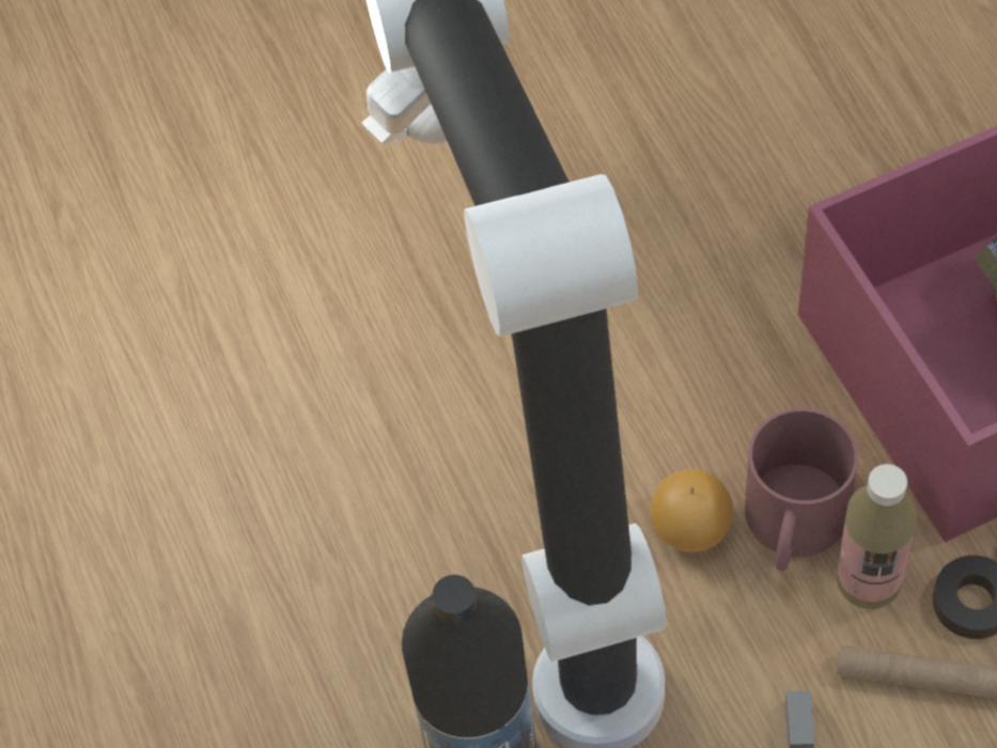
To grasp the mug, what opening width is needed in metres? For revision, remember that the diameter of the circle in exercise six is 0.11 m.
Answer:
0.09 m.
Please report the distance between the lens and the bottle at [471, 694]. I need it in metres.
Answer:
1.62 m.
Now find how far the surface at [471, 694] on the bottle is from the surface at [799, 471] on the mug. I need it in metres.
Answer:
0.46 m.
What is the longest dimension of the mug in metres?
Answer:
0.13 m.
